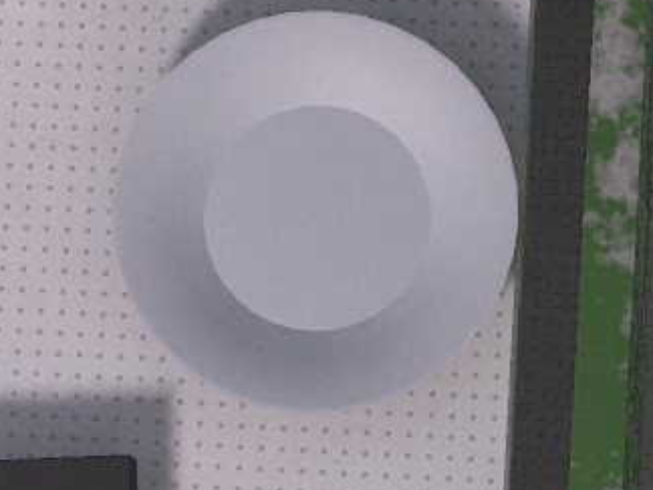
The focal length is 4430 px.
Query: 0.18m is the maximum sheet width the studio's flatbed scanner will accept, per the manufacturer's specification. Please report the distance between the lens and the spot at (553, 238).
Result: about 2.51m
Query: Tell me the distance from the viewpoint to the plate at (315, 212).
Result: about 1.81m
